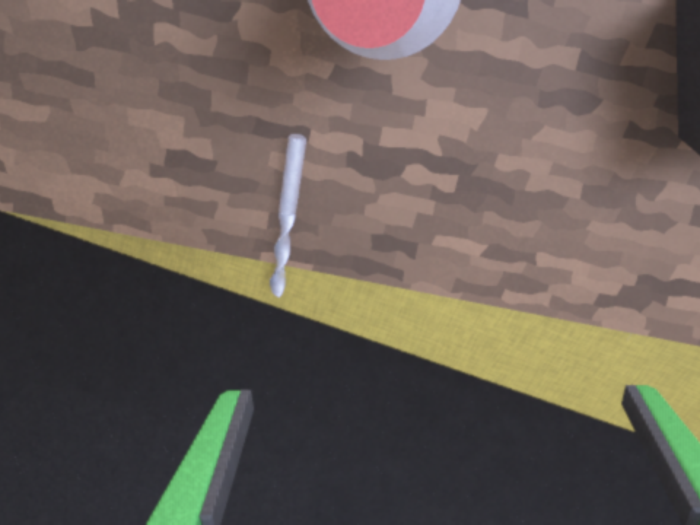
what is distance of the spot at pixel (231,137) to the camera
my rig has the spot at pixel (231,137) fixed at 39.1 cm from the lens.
That's given as 39.1 cm.
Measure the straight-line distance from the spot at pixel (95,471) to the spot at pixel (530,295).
It comes to 53.4 cm.
